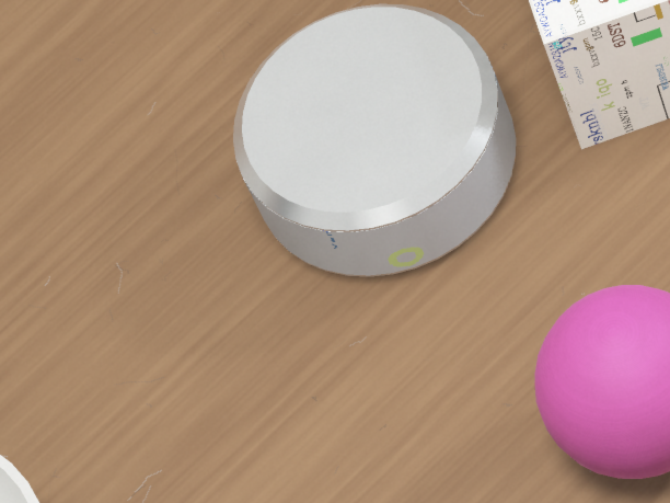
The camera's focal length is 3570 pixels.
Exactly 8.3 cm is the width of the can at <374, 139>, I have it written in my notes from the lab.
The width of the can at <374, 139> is 8.3 cm.
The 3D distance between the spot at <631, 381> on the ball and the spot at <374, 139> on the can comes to 13.6 cm.
